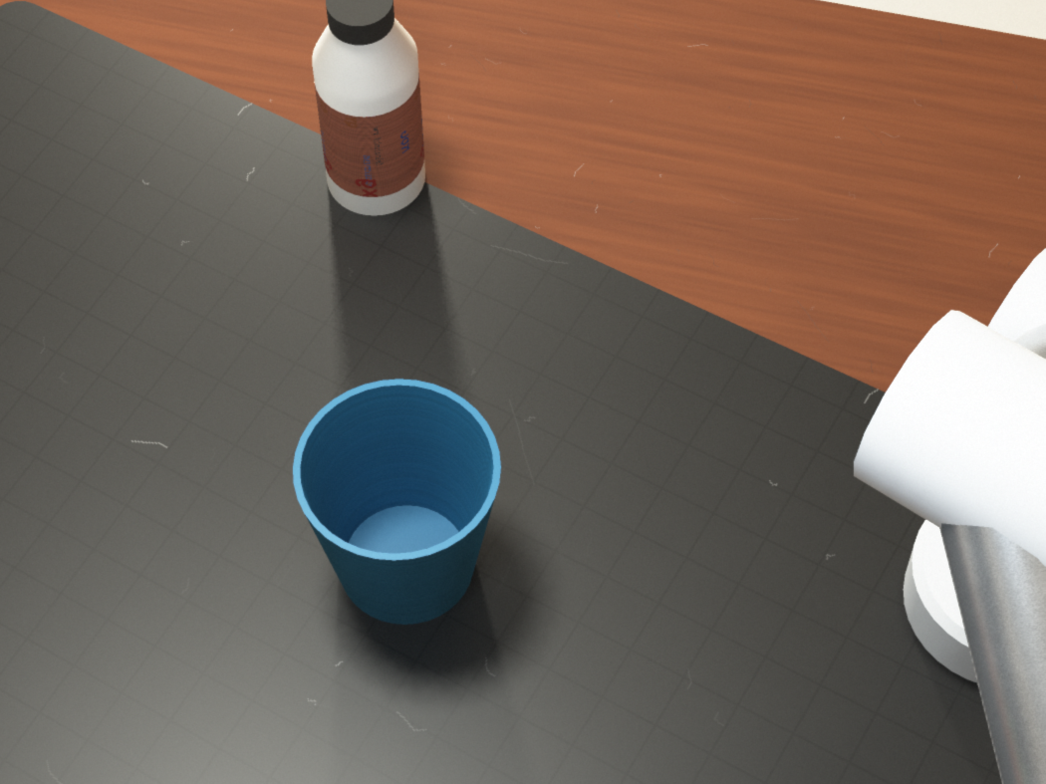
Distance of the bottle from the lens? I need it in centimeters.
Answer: 103.8 centimeters.
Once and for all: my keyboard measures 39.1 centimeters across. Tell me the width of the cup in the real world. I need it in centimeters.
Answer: 8.4 centimeters.
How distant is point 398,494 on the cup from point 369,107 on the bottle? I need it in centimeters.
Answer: 17.7 centimeters.
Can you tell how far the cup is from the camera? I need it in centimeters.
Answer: 101.3 centimeters.
